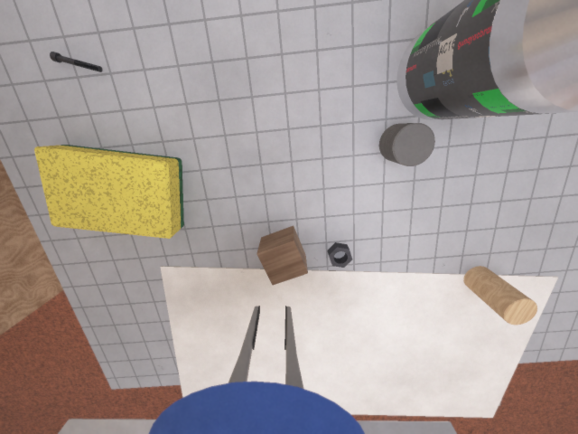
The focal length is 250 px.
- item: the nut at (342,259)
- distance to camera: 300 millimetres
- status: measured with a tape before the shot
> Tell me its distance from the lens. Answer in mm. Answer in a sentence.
The nut at (342,259) is at a depth of 300 millimetres.
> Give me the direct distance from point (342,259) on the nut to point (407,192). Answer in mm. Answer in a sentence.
The distance from point (342,259) on the nut to point (407,192) is 108 millimetres.
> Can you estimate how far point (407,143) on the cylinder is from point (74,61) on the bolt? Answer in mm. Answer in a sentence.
Measured in 3D, the distance from point (74,61) on the bolt to point (407,143) on the cylinder is 318 millimetres.
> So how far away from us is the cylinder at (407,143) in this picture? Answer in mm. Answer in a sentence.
The distance between the lens and the cylinder at (407,143) is 223 millimetres.
